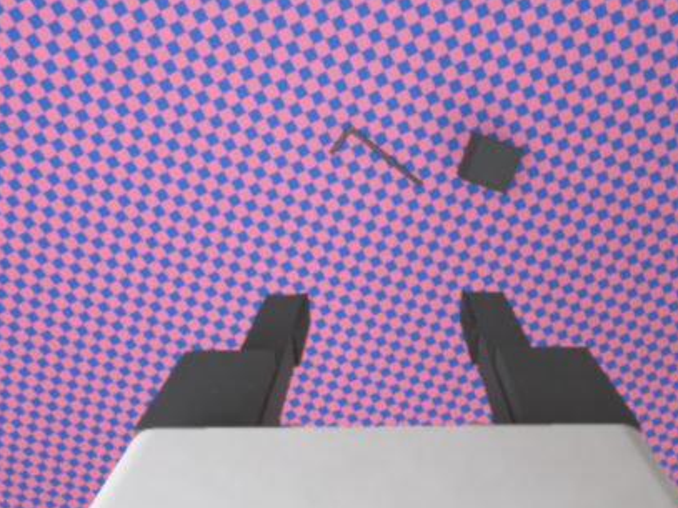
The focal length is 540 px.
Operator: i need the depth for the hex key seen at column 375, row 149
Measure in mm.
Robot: 452
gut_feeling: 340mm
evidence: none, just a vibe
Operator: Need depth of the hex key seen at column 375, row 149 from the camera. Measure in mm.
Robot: 452
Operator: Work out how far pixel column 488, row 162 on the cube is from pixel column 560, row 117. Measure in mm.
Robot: 83
